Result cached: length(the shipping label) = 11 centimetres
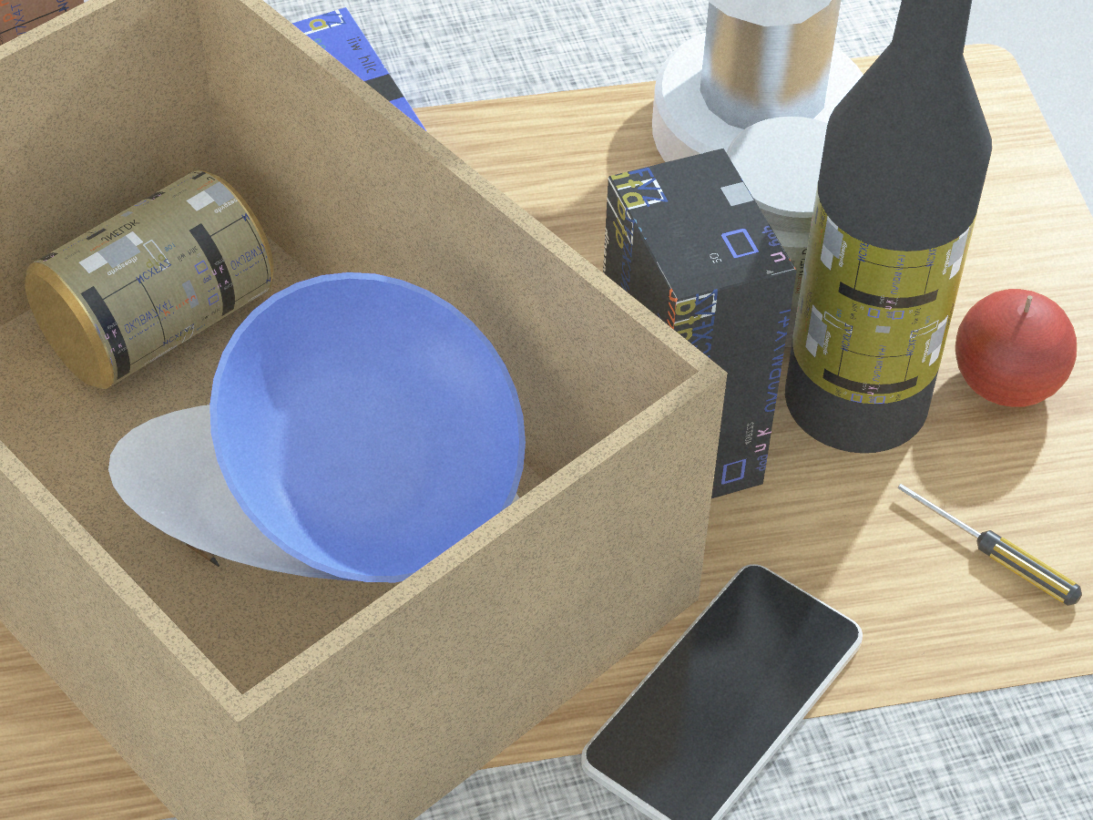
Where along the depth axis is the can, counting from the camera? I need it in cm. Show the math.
Real size ≈ 12.6 cm
Edges: (46, 339), (253, 213)
Size in the image = sqrt((253 - 46)^2 + (339 - 213)^2) = 242 px
Focal length ≈ 2150 px
Depth = focal length * real size / size in the image = 2150 * 12.6 / 242 = 111.9 cm
